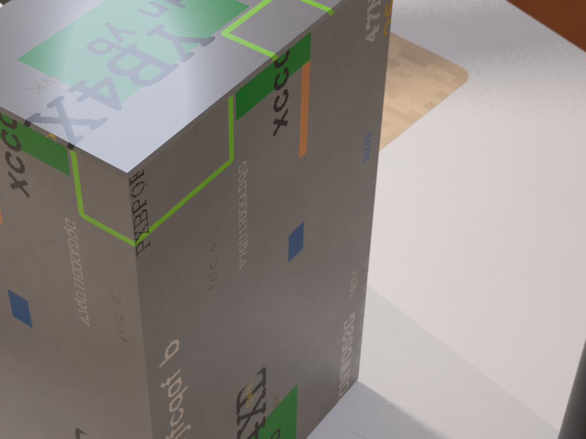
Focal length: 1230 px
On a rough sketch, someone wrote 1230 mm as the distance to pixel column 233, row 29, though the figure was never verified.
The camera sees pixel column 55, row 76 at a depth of 262 mm.
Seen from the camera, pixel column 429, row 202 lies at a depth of 887 mm.
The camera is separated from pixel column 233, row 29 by 276 mm.
